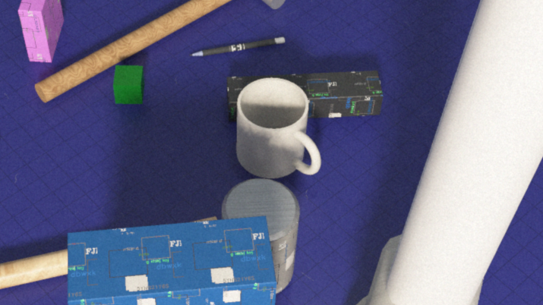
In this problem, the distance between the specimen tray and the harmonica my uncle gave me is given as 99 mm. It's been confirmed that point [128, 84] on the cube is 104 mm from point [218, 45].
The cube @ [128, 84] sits 779 mm from the camera.
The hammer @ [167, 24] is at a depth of 835 mm.
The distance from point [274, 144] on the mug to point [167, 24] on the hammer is 185 mm.
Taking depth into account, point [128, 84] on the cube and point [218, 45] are 104 mm apart.
